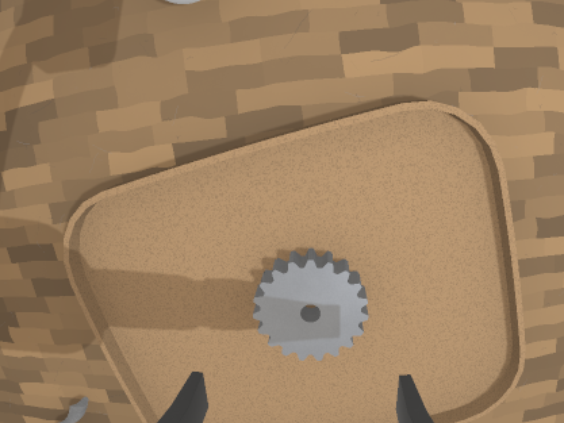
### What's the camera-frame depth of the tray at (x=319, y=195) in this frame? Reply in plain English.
The distance between the lens and the tray at (x=319, y=195) is 20.6 centimetres.

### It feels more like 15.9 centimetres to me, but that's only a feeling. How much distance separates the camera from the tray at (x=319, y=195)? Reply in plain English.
The depth of the tray at (x=319, y=195) is 20.6 centimetres.

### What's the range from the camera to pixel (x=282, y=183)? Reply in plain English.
The distance between the lens and pixel (x=282, y=183) is 20.6 centimetres.

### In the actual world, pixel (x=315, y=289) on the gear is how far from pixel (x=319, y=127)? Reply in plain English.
The distance from pixel (x=315, y=289) on the gear to pixel (x=319, y=127) is 7.3 centimetres.

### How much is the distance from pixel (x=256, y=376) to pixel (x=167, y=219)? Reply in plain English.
A straight line from pixel (x=256, y=376) to pixel (x=167, y=219) would be 9.8 centimetres long.

